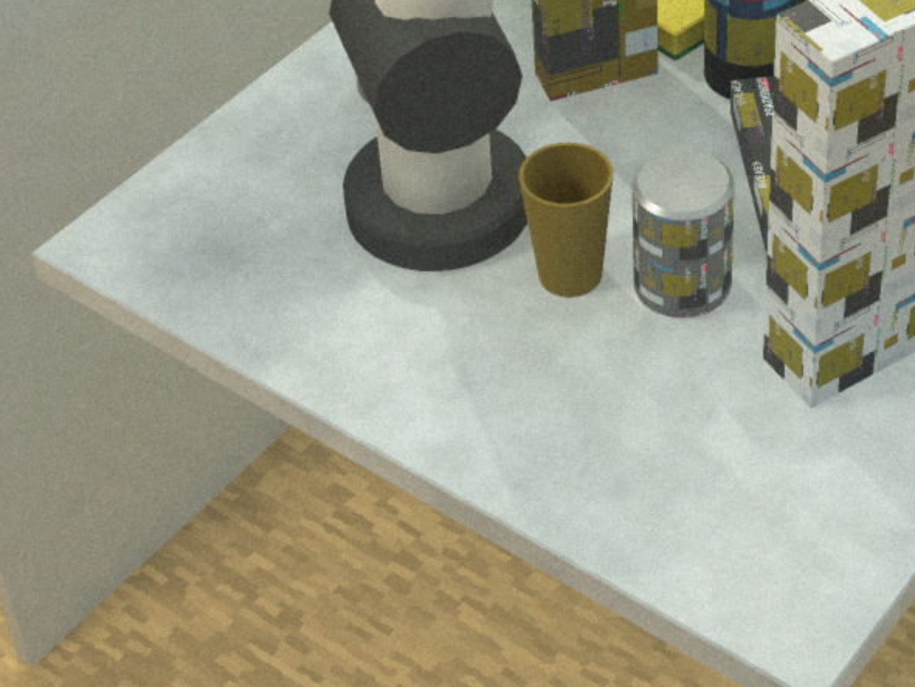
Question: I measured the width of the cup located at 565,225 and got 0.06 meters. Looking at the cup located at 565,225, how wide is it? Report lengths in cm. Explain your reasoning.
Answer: Physical size ≈ 6.0 cm (your figure)
Answer: 6.0 cm
